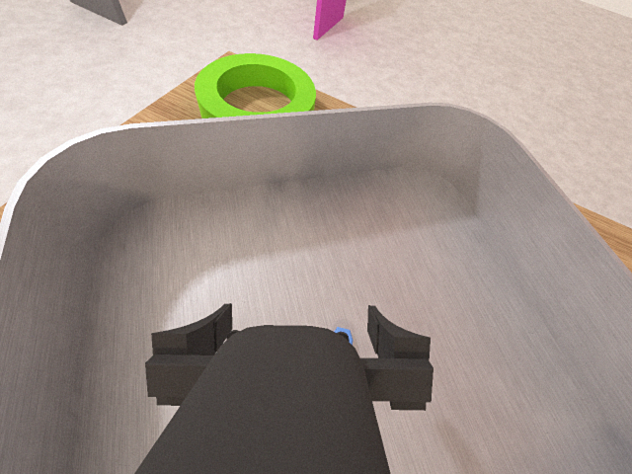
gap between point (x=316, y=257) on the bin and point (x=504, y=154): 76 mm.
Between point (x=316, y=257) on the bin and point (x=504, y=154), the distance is 76 mm.
